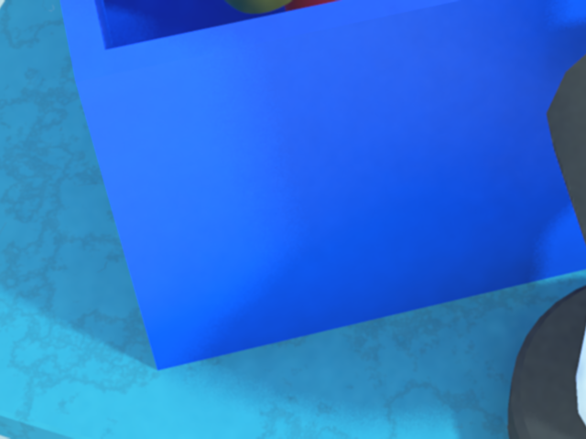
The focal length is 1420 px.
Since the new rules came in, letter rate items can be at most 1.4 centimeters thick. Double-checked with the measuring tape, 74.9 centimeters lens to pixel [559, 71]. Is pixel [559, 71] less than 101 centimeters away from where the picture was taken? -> yes
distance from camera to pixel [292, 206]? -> Pixel [292, 206] is at a depth of 79 centimeters.
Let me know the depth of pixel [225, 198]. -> The range from the camera to pixel [225, 198] is 77 centimeters.
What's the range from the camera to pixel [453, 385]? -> Pixel [453, 385] is at a depth of 87.6 centimeters.
